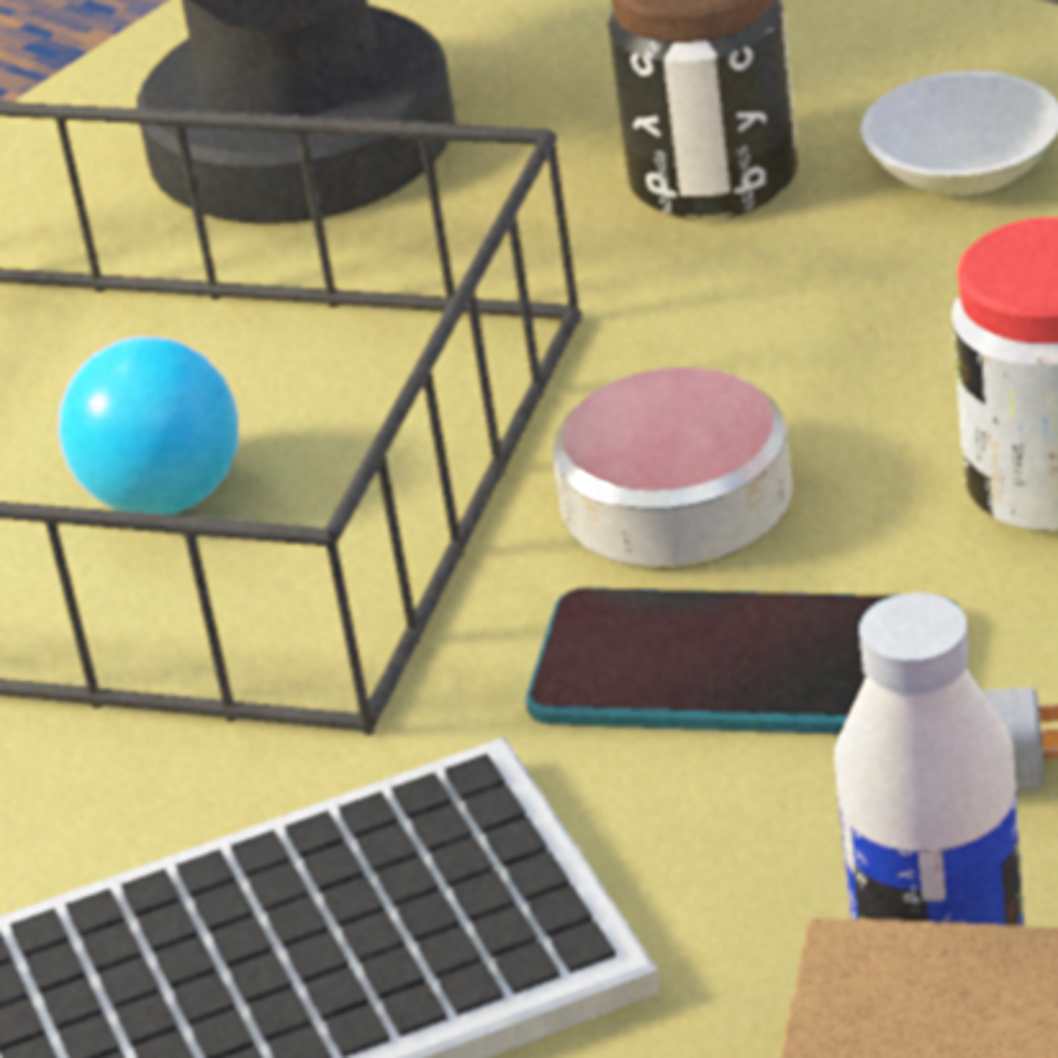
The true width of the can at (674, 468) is 0.3ft.
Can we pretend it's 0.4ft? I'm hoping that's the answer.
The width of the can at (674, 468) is 0.3ft.
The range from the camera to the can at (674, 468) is 4.5ft.
